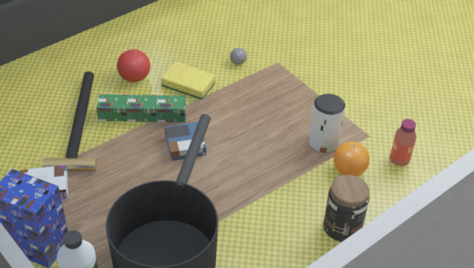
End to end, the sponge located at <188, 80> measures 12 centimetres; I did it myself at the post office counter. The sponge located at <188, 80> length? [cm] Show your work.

Real span = 12.0 cm (your figure)
So the length is 12.0 cm.
